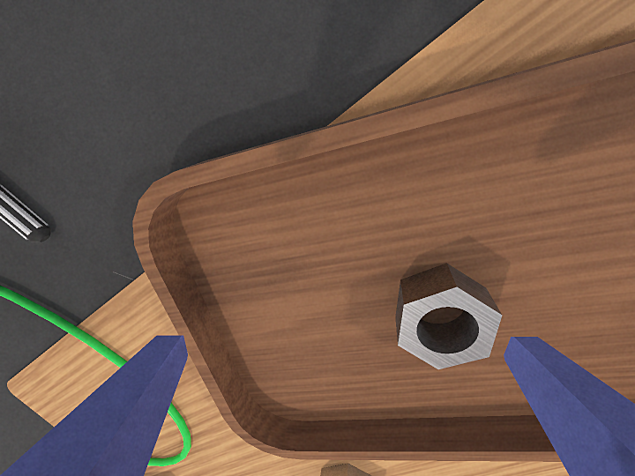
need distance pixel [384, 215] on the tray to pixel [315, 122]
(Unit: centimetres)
I'd say 5cm.
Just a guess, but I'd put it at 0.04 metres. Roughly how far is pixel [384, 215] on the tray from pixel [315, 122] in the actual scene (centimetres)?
That's roughly 5cm.
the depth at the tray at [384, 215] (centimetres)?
13.7cm.
